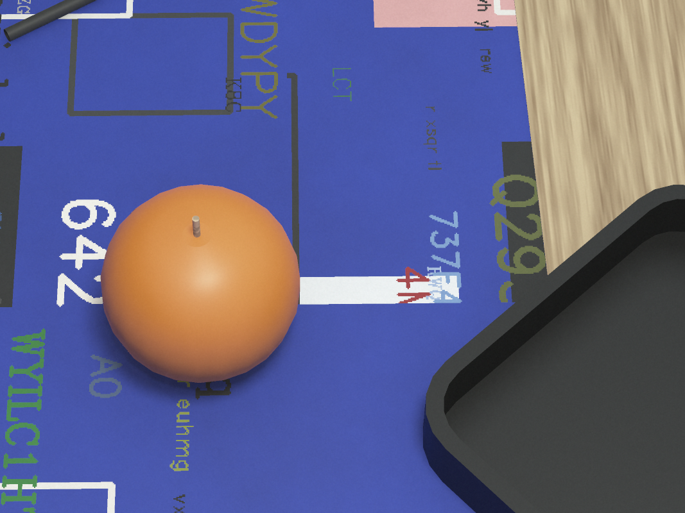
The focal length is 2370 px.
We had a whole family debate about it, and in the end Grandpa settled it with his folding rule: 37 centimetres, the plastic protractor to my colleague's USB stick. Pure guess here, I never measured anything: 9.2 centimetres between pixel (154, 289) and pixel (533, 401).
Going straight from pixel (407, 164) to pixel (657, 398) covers 13.8 centimetres.
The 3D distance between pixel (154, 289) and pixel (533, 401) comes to 14.7 centimetres.
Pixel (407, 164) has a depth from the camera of 91.9 centimetres.
